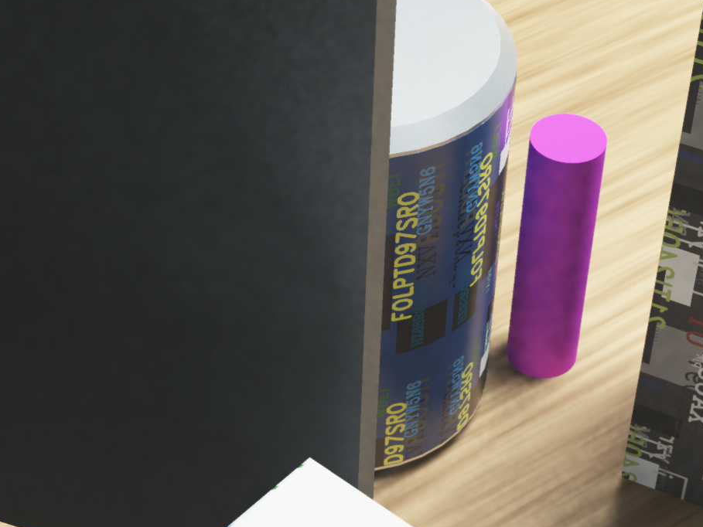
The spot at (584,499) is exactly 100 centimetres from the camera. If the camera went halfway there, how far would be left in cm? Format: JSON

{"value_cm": 50}

